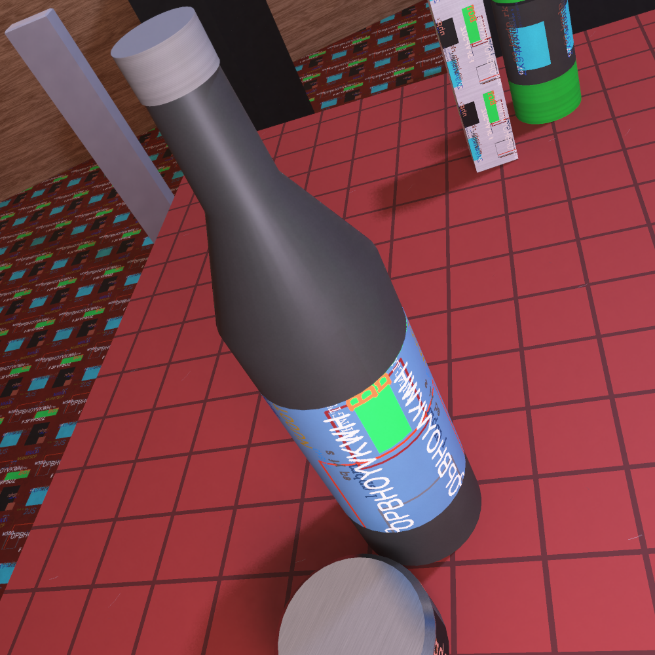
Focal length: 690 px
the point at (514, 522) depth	39 cm
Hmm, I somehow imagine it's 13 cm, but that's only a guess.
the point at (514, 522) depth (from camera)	39 cm
